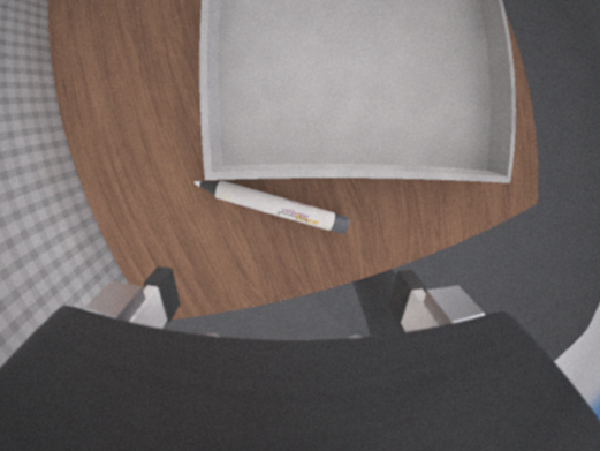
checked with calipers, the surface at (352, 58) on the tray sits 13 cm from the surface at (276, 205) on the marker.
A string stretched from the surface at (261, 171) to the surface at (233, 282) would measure 12.1 cm.
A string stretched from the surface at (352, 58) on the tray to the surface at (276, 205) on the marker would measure 13 cm.
